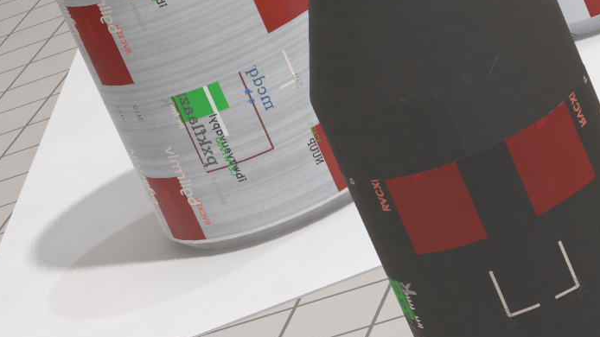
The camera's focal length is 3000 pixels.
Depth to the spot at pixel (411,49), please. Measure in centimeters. Depth: 51.7 centimeters.
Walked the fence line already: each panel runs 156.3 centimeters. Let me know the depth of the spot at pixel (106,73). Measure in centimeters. Around 78.5 centimeters.
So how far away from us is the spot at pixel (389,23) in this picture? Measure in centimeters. Close to 51.8 centimeters.
